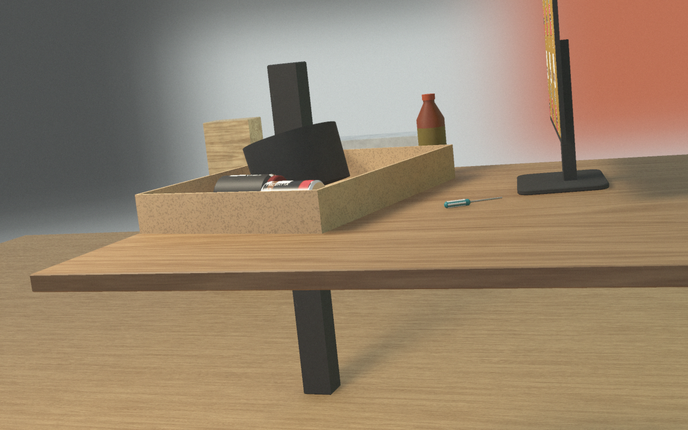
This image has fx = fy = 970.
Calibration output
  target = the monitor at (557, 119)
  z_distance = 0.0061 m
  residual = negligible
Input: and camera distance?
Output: 0.0061 m can't be right. It looks like about 1.73 m.
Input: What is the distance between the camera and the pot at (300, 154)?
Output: It's 1.9 m away.
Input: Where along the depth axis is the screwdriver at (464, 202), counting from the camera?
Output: I'd estimate 1.77 m.
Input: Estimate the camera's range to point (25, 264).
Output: Depth: 6.69 m.
